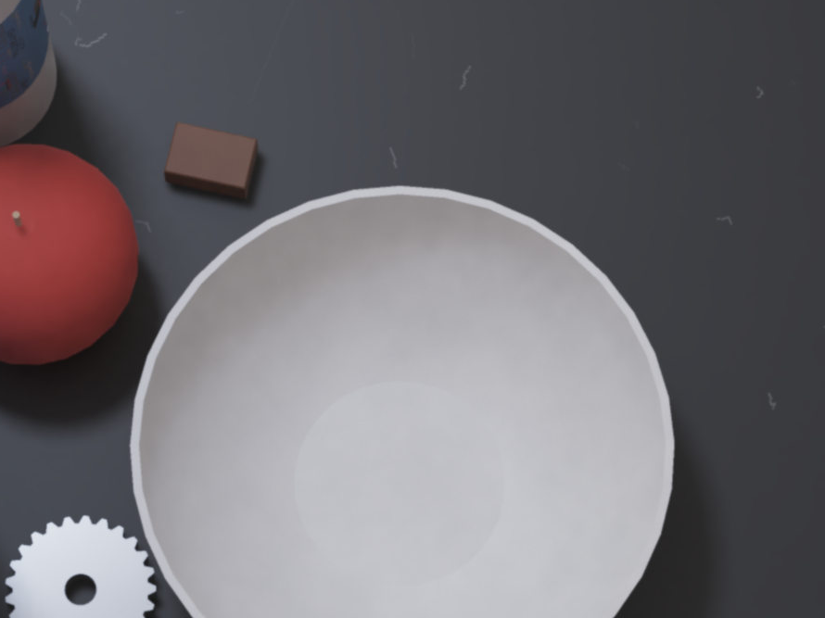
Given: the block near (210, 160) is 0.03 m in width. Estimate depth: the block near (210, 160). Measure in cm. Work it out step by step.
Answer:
True span = 3.0 cm (given)
Opposite edges: (204, 189), (217, 131)
Span in pixels = √((217 − 204)² + (189 − 131)²) = 59 px
Focal length ≈ 3440 px
Depth = focal length × true span / span in pixels = 3440 × 3.0 / 59 = 174.9 cm
